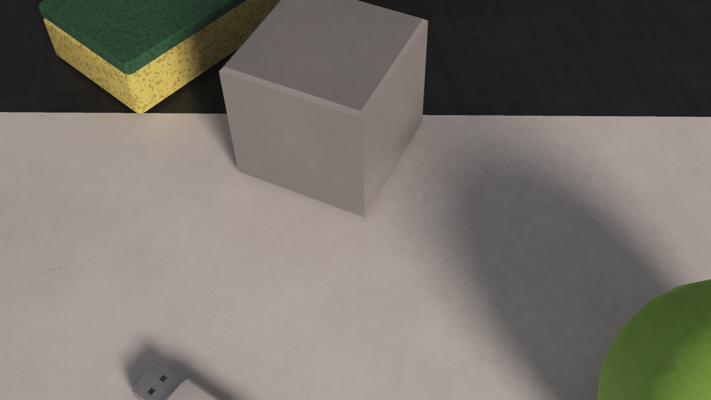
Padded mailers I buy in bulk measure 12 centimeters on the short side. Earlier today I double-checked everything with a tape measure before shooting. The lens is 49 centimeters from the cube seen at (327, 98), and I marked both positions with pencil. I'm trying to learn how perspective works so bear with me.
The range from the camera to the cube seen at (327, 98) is 49 centimeters.
